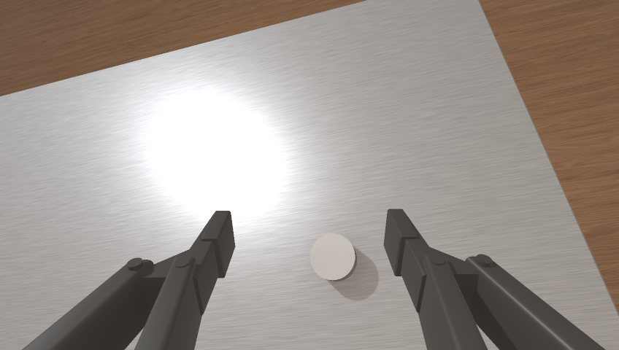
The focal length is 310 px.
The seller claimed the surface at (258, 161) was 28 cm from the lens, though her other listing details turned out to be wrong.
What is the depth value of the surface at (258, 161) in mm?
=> roughly 313 mm
